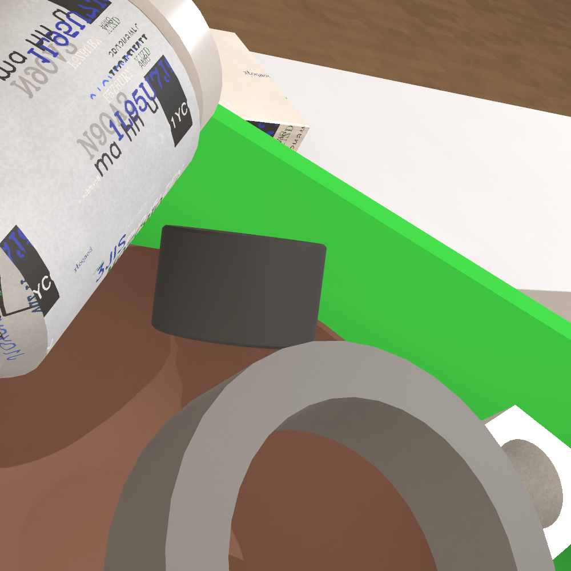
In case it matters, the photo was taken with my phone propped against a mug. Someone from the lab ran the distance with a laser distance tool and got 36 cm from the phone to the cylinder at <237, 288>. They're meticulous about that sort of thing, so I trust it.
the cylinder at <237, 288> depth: 36 cm
